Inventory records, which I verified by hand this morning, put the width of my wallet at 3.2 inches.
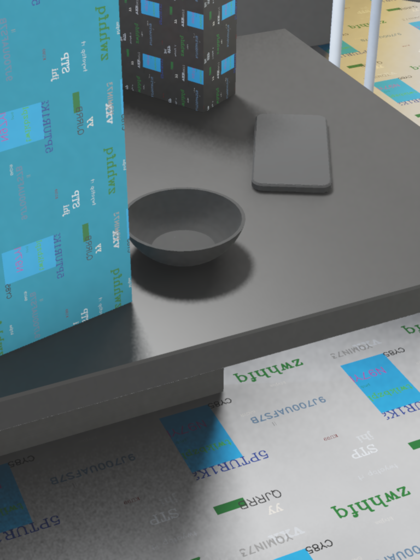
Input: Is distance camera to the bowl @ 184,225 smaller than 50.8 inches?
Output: yes
